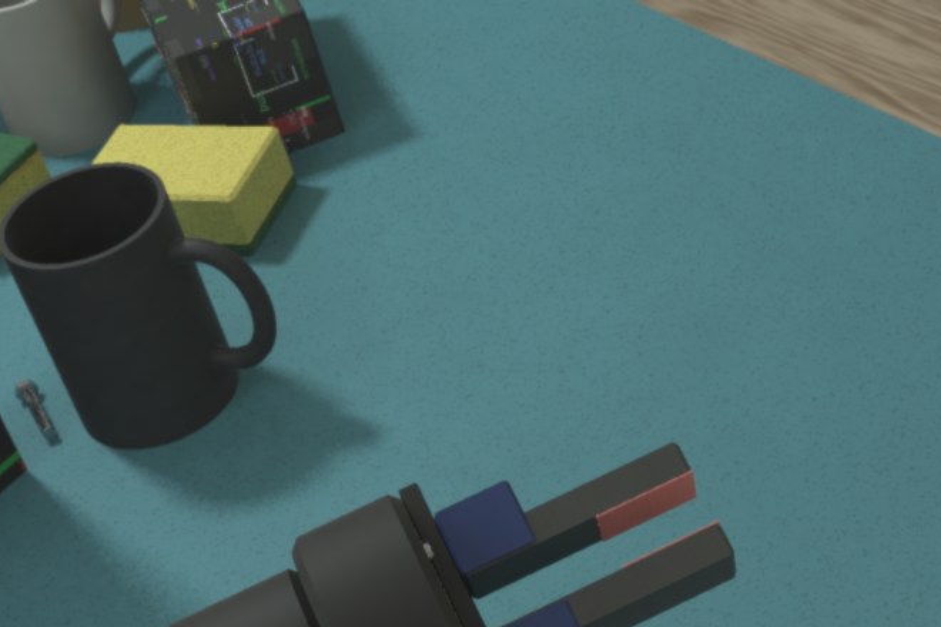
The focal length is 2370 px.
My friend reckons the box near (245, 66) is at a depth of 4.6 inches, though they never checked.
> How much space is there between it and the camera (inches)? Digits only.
44.5
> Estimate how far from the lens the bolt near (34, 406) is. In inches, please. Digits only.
41.3
